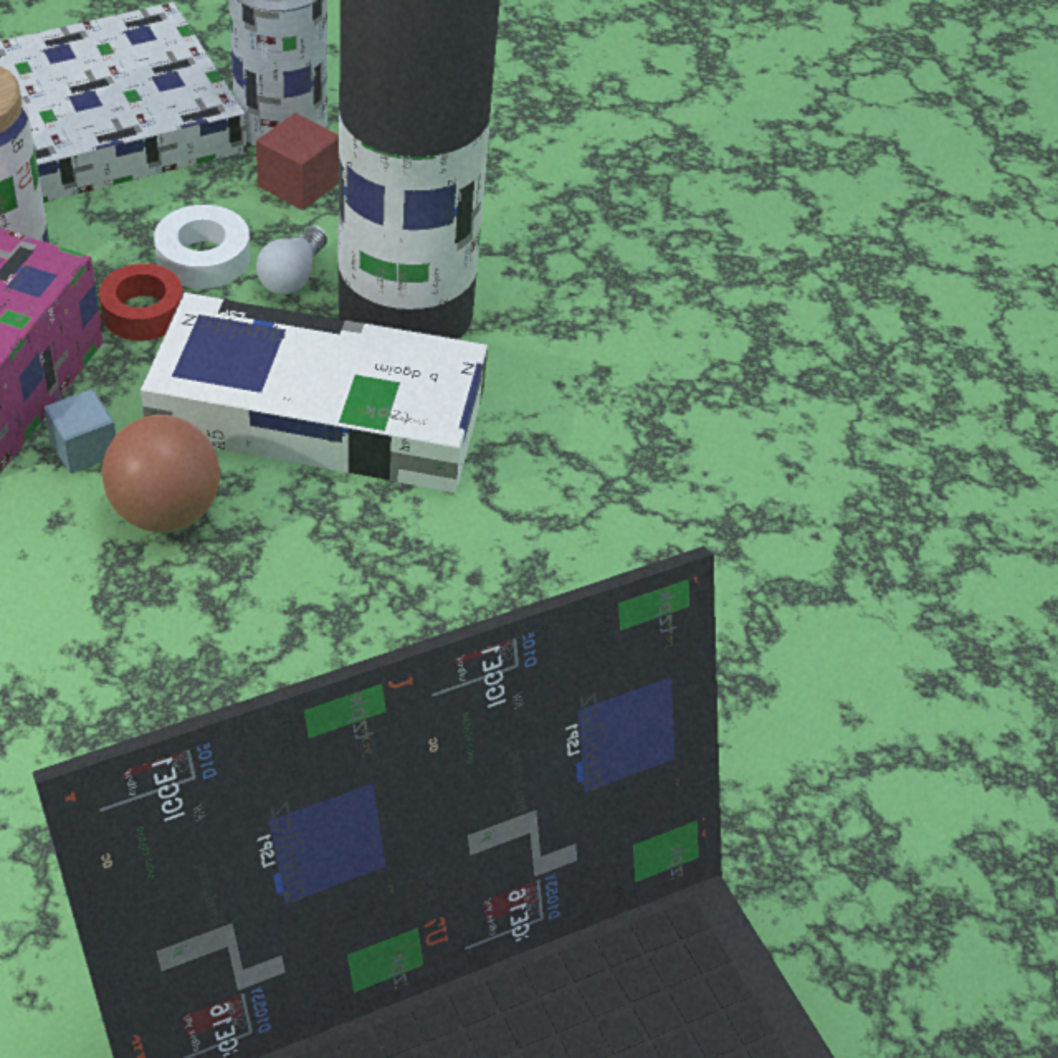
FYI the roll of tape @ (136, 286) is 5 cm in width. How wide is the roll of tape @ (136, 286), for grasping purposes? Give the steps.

Real size = 5.0 cm, as given
No estimate is needed, so the answer is 5.0 cm.
